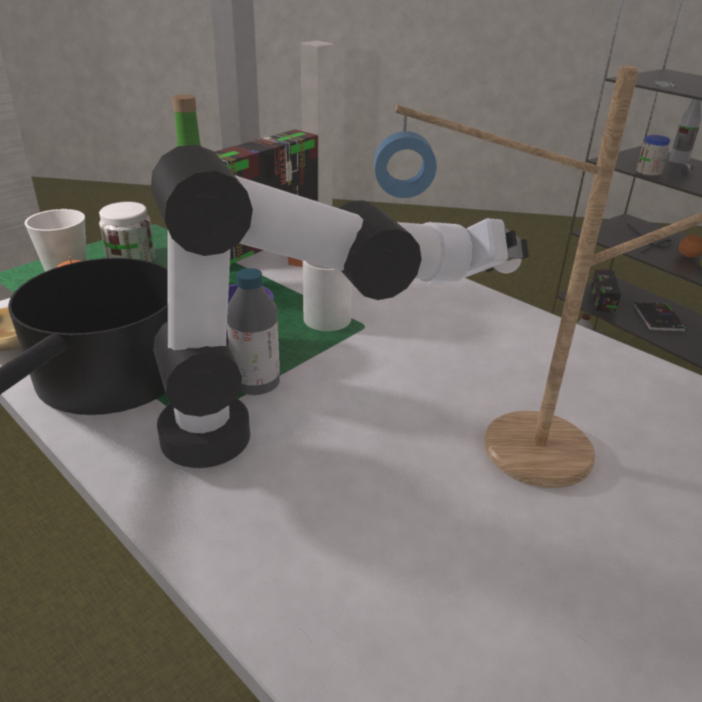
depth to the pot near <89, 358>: 740 mm
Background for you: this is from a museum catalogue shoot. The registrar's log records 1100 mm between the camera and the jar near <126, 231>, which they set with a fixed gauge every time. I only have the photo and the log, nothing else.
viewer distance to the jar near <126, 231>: 1100 mm
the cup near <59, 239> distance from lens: 1052 mm
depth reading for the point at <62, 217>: 1117 mm
